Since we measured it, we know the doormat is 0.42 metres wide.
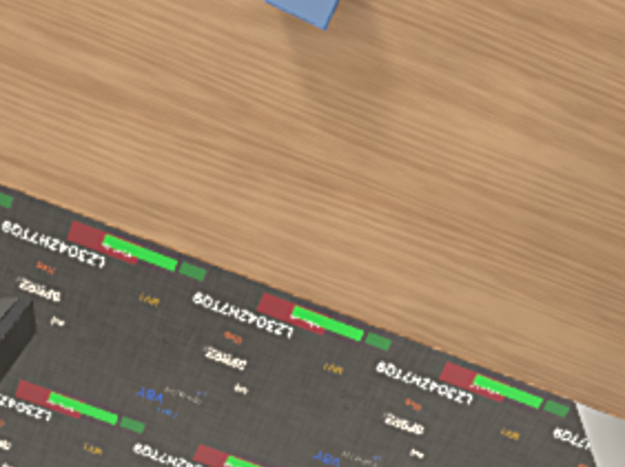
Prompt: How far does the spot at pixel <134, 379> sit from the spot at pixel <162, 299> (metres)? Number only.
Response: 0.156

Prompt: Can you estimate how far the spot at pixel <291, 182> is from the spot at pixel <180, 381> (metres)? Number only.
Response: 1.101

